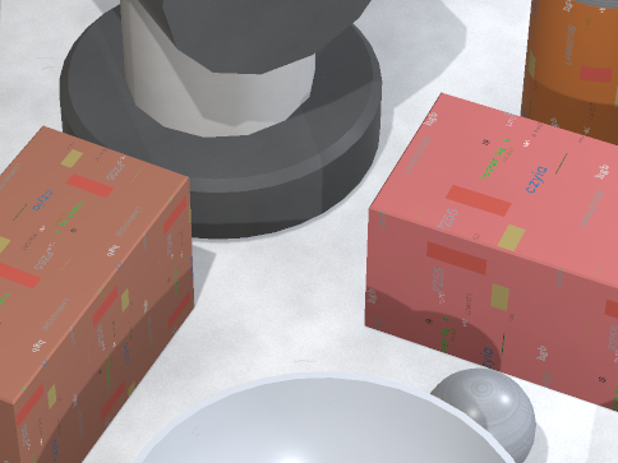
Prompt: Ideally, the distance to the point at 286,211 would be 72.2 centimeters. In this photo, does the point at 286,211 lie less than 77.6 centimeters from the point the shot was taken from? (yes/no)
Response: No.

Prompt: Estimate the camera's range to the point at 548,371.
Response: 87.6 centimeters.

